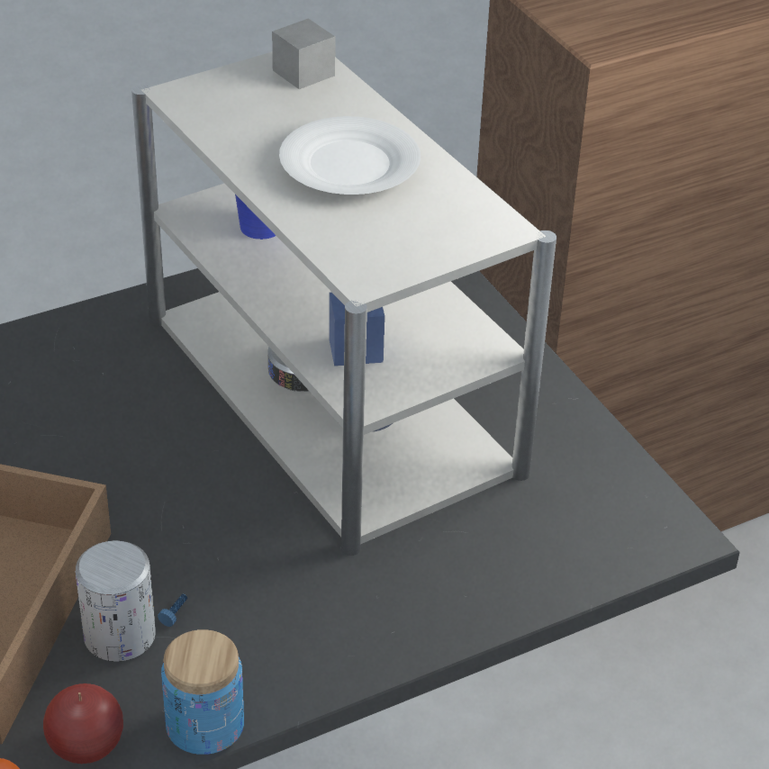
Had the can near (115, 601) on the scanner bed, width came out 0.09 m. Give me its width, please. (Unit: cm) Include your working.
True size ≈ 9.0 cm, as given
There's nothing to calculate: the width is 9.0 cm.
